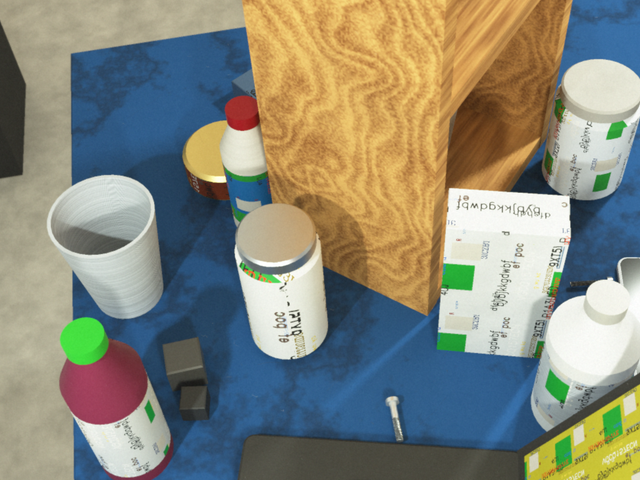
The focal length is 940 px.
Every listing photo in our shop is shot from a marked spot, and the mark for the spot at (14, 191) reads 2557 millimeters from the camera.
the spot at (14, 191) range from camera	2557 millimeters
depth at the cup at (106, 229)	1058 millimeters
